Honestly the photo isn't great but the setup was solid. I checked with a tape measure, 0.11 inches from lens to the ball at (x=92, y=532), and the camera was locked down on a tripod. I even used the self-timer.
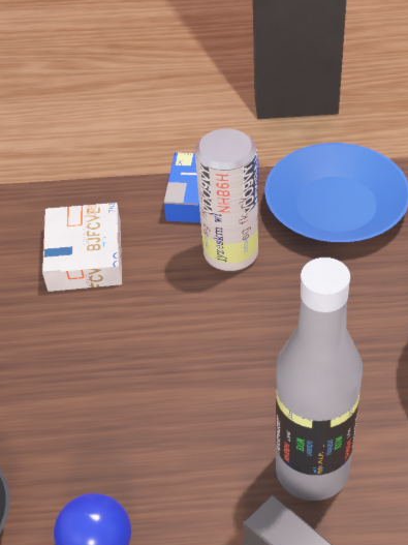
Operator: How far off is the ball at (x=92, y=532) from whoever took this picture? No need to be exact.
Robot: That 0.11 inches doesn't fit this picture. I'd estimate 25 inches.
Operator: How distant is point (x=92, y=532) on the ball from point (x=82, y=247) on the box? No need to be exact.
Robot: Somewhere around 12 inches.
